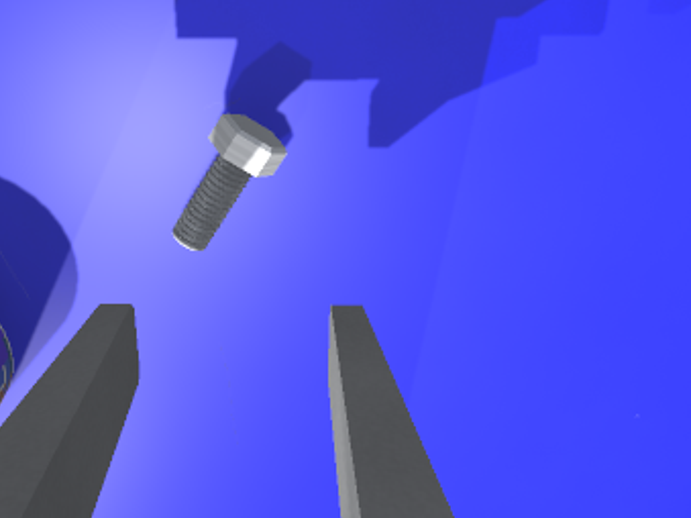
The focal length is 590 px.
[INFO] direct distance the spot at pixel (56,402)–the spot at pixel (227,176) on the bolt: 9.1cm.
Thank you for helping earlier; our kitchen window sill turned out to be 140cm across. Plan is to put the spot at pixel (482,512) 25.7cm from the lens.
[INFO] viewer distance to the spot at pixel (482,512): 25.6cm.
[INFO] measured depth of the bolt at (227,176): 16cm.
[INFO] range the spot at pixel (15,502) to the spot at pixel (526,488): 22.3cm.
